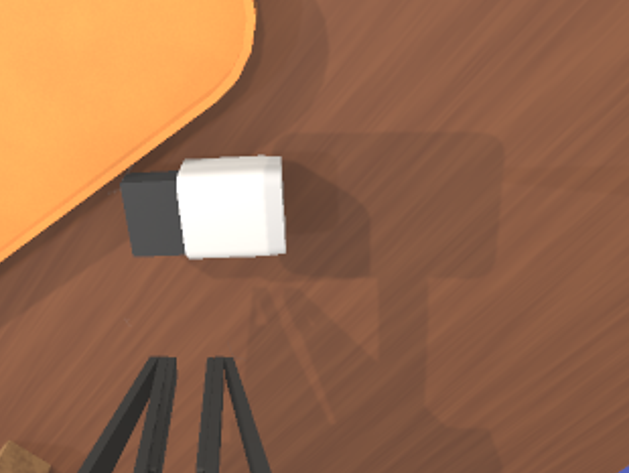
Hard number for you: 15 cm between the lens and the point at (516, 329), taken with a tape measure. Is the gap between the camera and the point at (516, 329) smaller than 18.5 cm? Yes.
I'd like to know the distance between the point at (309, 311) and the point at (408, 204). Roughly 3.6 cm.
